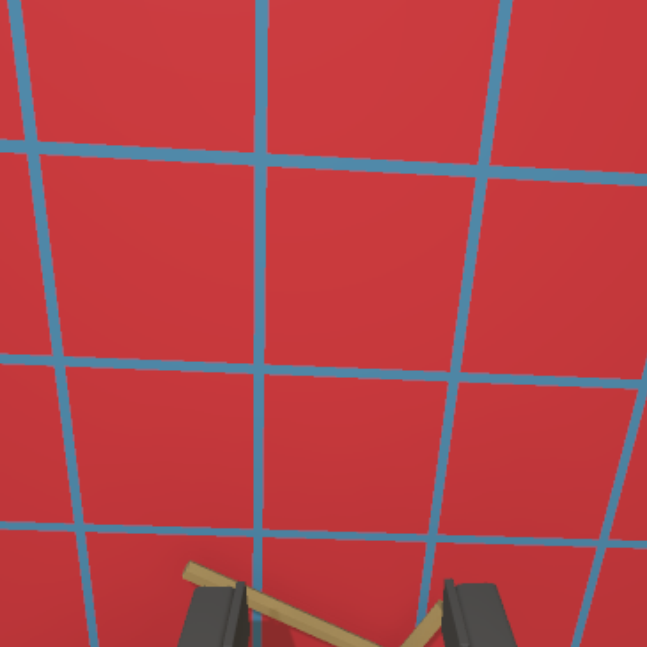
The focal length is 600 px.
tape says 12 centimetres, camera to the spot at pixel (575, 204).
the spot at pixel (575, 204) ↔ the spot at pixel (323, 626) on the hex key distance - 11.4 centimetres
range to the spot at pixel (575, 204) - 12 centimetres
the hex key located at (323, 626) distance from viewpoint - 14.5 centimetres
